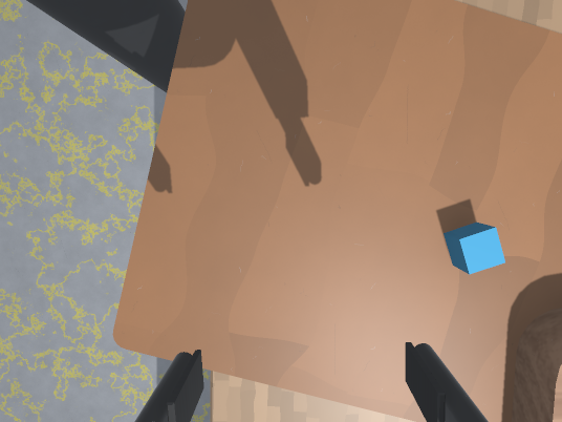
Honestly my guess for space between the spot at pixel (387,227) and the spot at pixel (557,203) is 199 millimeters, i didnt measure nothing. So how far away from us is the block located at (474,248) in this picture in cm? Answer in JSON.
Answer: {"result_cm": 21.9}
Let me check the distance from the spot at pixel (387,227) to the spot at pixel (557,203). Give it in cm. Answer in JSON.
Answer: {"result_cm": 11.4}
